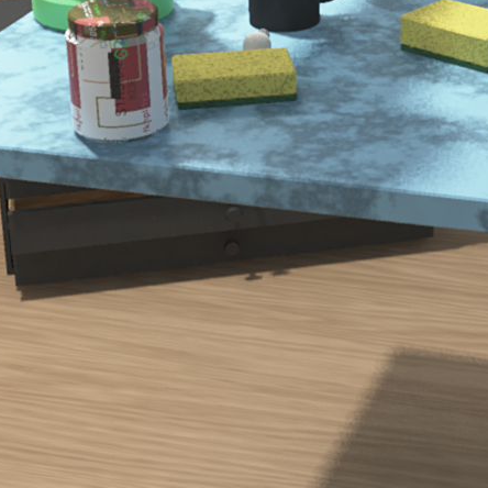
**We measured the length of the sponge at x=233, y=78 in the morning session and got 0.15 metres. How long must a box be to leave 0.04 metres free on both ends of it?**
0.23 metres

